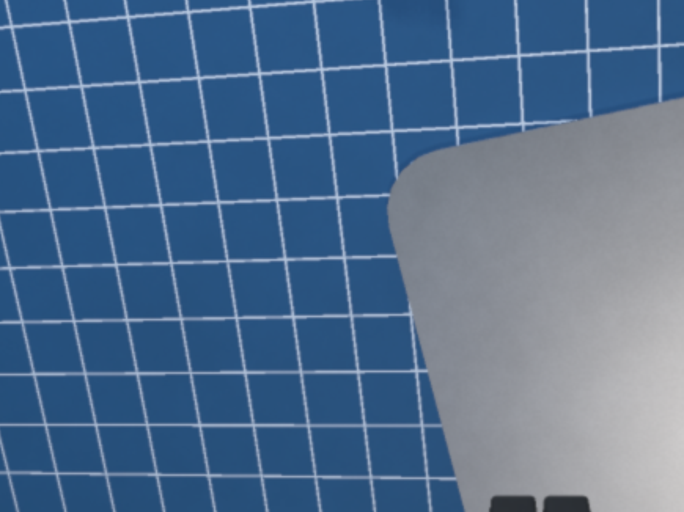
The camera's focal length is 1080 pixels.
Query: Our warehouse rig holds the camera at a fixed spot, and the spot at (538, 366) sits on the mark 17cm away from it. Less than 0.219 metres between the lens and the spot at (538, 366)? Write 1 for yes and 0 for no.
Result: 1
